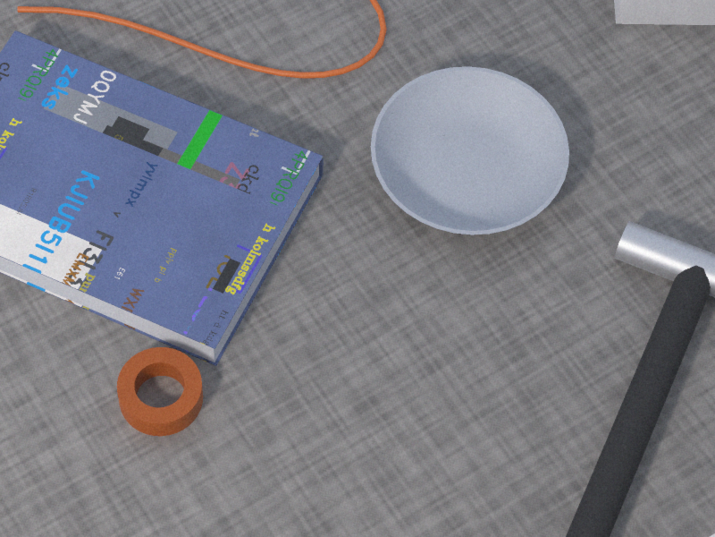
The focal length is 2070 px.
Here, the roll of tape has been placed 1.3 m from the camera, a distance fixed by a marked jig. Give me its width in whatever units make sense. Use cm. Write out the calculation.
Distance from the camera = 130.0 cm (your figure)
Endpoints: (117, 391), (202, 391)
Span in the image = 202 - 117 = 85 px
Actual span = distance from the camera * span in the image / focal length = 130.0 * 85 / 2070 = 5.3 cm
